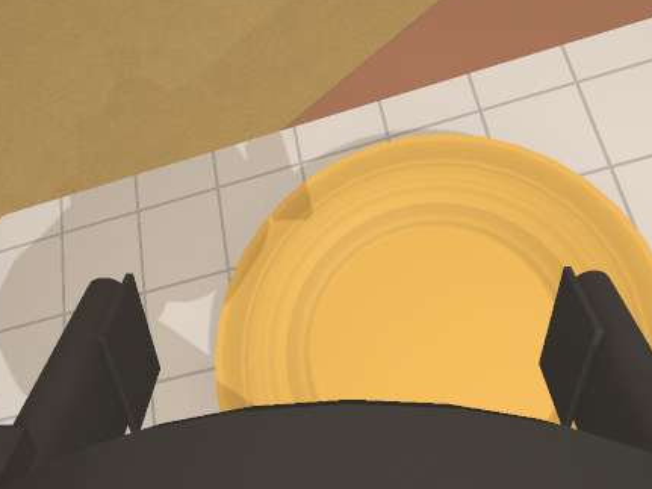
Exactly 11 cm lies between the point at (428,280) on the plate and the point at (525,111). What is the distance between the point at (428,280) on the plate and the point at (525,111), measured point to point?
It's 11 cm, as stated.
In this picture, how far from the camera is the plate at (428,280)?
Depth: 30 cm.
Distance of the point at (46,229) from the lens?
37.8 cm from the camera.
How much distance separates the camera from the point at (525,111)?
The camera is 32 cm from the point at (525,111).
